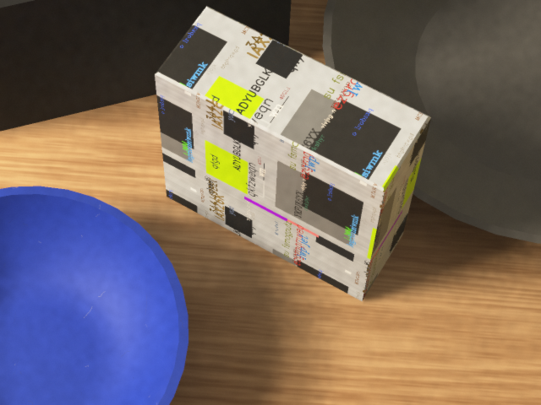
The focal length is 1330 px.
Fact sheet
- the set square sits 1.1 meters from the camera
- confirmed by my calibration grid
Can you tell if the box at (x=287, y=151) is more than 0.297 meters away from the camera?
Yes.
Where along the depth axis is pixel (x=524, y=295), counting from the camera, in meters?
0.45 meters.
